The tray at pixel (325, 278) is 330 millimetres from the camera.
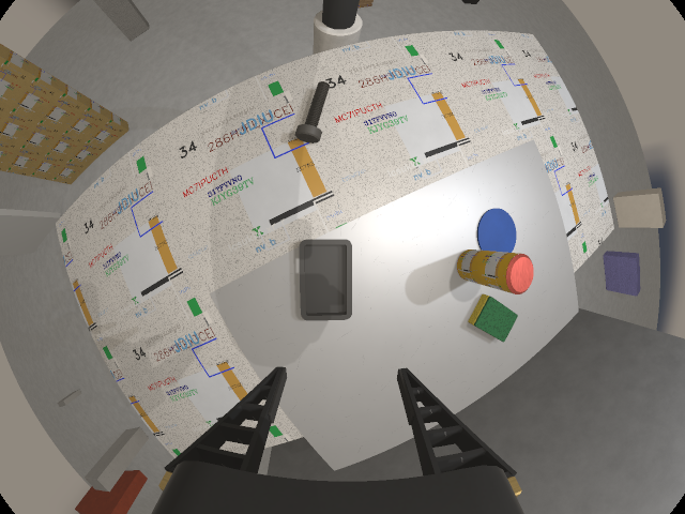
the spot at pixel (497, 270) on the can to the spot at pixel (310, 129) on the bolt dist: 273 millimetres
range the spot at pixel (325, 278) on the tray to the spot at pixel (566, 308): 495 millimetres
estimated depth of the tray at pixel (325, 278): 330 millimetres
